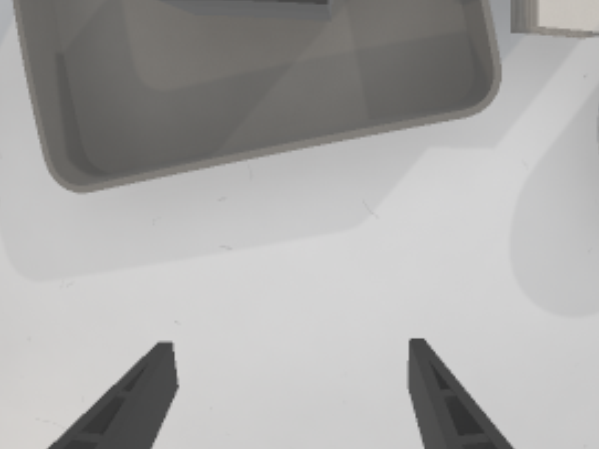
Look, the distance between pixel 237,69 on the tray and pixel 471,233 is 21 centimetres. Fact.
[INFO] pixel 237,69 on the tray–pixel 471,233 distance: 21 centimetres
